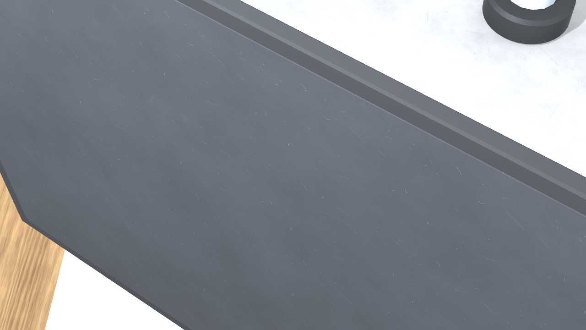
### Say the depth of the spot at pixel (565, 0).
1.002 metres

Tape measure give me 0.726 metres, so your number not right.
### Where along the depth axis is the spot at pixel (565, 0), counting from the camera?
0.726 metres

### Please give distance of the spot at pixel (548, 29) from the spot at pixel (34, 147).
0.431 metres

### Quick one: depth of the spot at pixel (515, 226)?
0.251 metres

